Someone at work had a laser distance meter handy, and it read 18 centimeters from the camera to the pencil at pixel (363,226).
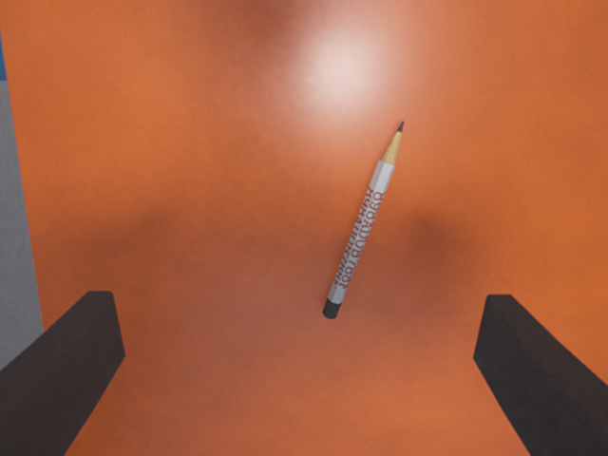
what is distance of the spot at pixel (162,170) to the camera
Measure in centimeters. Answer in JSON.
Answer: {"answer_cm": 17.9}
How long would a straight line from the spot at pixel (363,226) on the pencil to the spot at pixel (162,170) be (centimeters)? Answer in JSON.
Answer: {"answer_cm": 9.2}
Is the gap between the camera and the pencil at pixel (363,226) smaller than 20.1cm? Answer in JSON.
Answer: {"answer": true}
